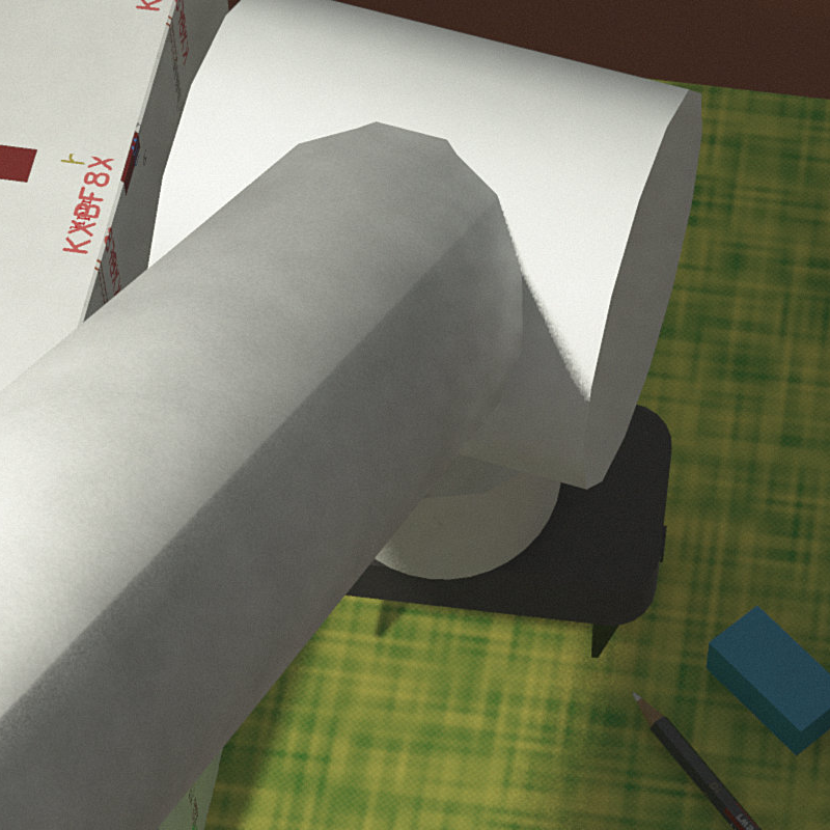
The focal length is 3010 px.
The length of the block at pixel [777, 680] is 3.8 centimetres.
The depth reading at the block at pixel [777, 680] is 80.1 centimetres.
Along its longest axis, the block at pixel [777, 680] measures 3.8 centimetres.
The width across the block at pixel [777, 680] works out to 2.2 centimetres.
